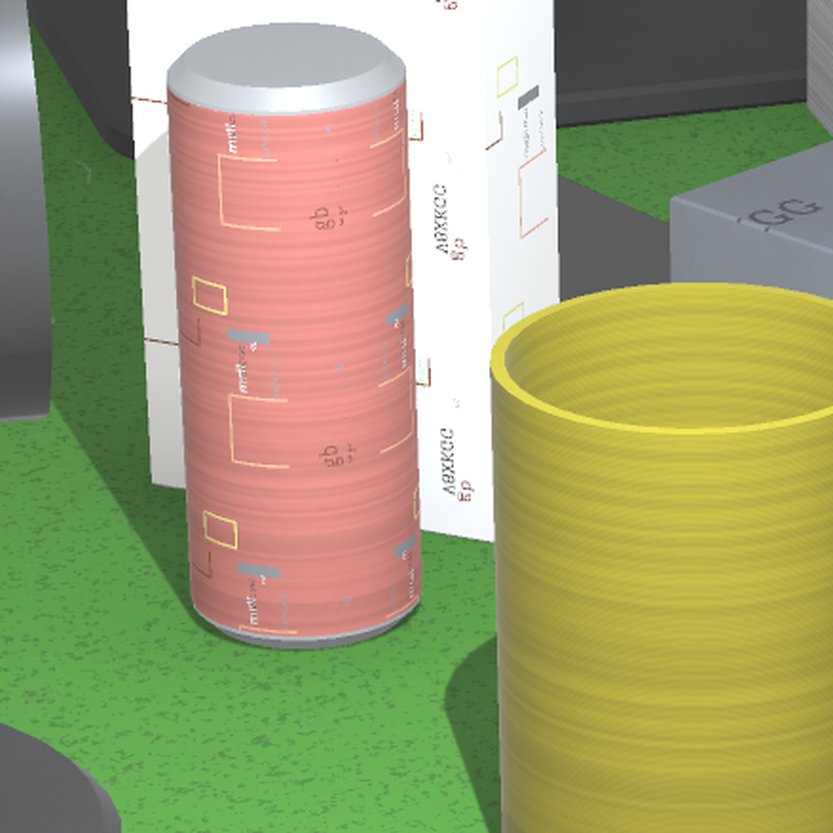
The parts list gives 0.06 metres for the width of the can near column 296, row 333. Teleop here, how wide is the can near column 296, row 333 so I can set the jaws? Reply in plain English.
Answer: 0.06 metres, as you mentioned.
